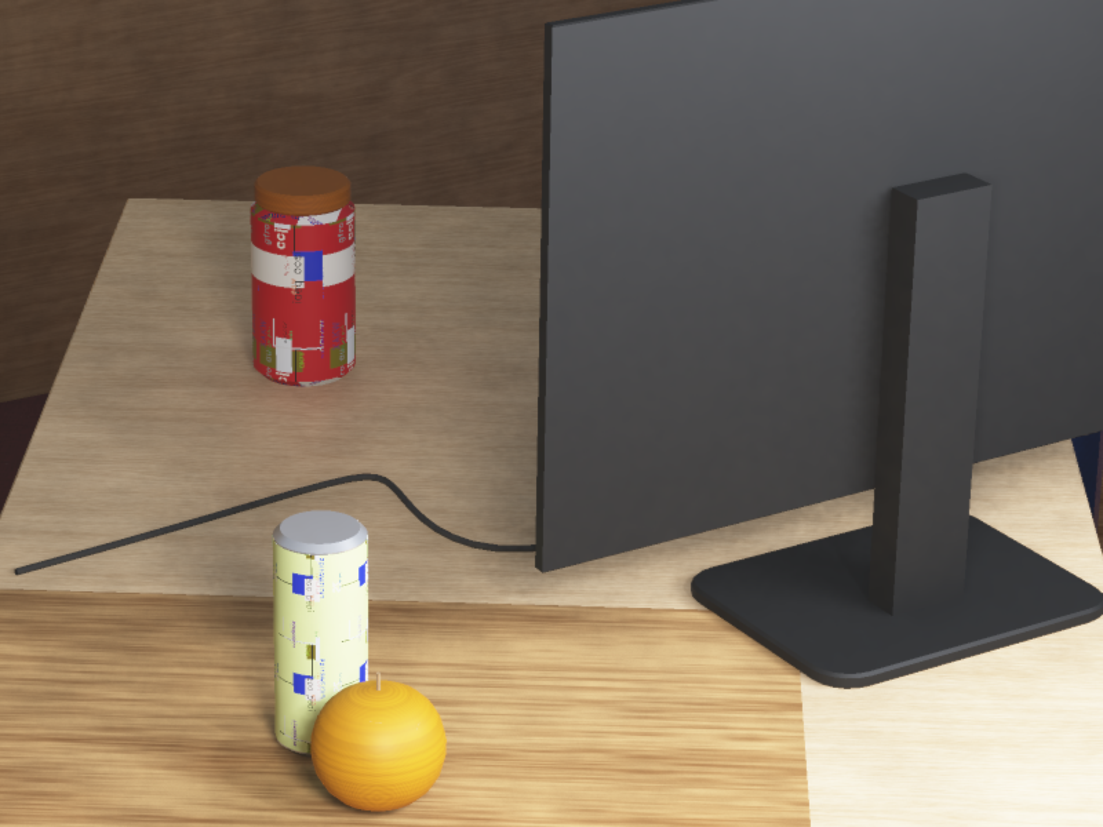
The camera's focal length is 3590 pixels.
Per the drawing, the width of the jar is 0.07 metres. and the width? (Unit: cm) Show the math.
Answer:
Real span ≈ 7.0 cm (given)
So the width is 7.0 cm.
